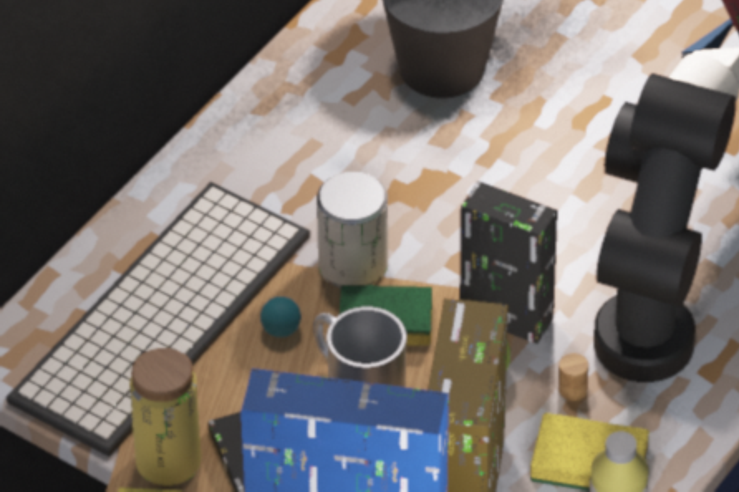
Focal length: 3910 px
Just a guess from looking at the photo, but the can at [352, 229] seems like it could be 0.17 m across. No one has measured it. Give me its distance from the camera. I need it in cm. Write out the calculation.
Real size ~ 7.2 cm
Edge pixels: (317, 230), (386, 230)
Size in the image = 386 - 317 = 69 px
Depth = focal length * real size / size in the image = 3910 * 7.2 / 69 = 408.0 cm
